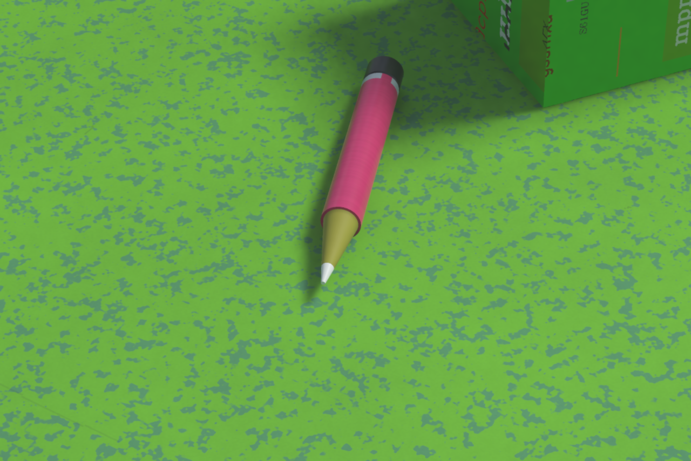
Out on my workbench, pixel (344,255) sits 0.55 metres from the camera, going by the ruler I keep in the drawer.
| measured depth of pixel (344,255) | 0.55 metres |
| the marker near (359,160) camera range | 0.56 metres |
